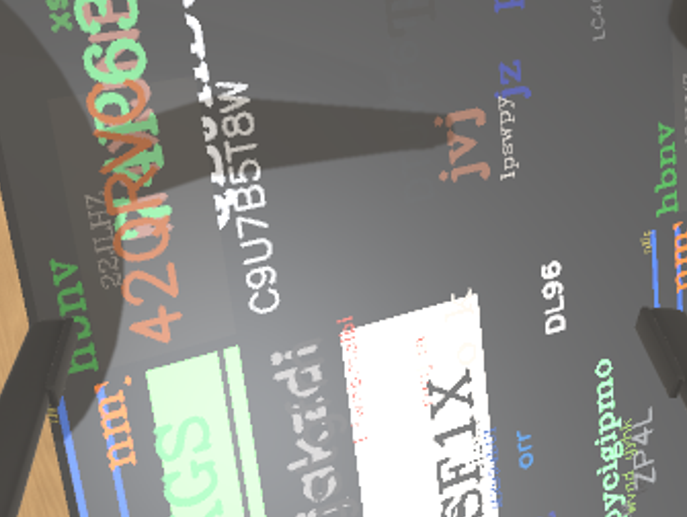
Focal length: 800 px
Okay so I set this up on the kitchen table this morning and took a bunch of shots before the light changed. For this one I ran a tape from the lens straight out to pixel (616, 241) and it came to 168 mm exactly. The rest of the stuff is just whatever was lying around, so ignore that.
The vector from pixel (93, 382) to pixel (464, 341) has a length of 70 mm.
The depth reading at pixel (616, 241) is 168 mm.
